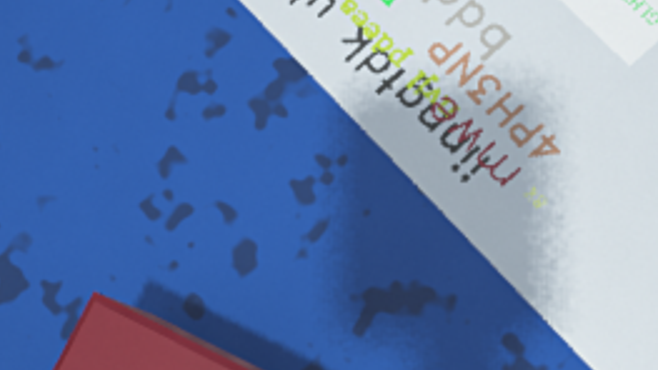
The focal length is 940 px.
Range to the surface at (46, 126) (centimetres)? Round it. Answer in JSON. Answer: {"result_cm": 22}
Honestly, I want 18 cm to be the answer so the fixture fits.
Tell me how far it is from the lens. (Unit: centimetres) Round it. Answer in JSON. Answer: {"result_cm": 22}
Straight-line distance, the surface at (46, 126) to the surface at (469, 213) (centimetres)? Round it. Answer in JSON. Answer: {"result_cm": 10}
